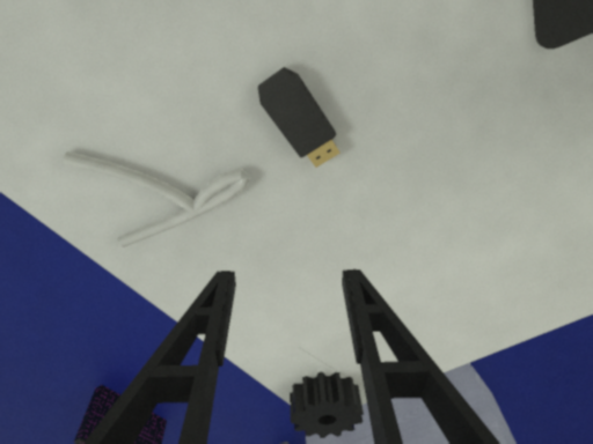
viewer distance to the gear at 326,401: 284 millimetres
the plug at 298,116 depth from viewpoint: 175 millimetres
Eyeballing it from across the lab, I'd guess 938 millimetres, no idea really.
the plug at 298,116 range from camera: 175 millimetres
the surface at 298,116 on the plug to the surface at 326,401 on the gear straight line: 211 millimetres
